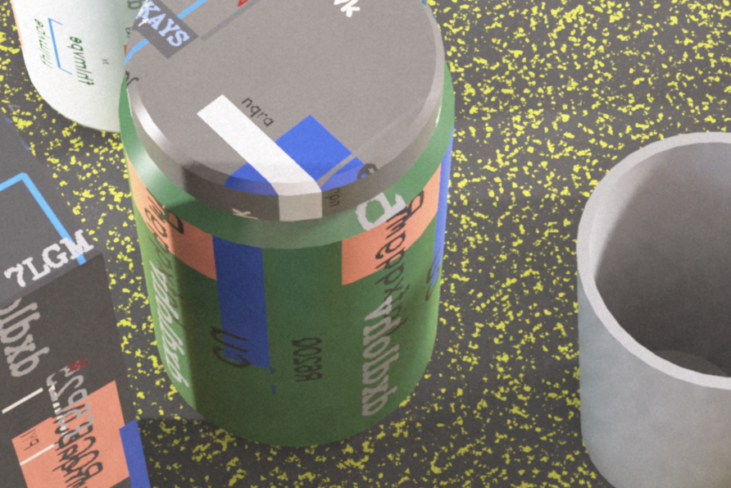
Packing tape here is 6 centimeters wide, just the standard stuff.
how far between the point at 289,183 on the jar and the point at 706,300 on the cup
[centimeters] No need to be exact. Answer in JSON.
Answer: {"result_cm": 15}
